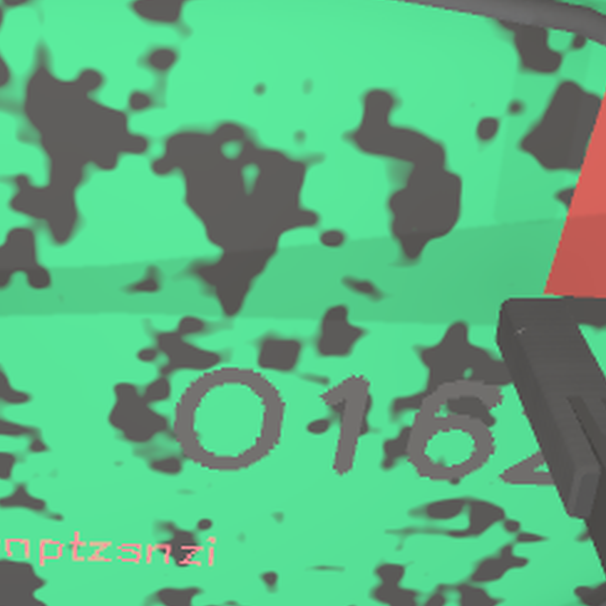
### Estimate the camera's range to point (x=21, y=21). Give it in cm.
roughly 10.9 centimeters

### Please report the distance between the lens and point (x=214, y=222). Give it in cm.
roughly 12.7 centimeters

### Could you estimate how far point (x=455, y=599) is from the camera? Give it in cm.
roughly 17.6 centimeters

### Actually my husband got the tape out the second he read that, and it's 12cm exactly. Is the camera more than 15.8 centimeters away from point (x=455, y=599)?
nope

